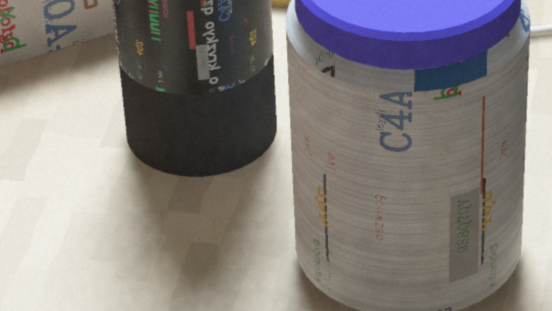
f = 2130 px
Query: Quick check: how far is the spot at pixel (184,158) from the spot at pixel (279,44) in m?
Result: 0.094 m
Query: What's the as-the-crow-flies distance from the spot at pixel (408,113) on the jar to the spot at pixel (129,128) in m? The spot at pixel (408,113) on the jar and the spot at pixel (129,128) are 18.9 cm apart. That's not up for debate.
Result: 0.189 m
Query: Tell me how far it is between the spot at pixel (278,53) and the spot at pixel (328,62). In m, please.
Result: 0.21 m
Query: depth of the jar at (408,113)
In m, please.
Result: 0.764 m
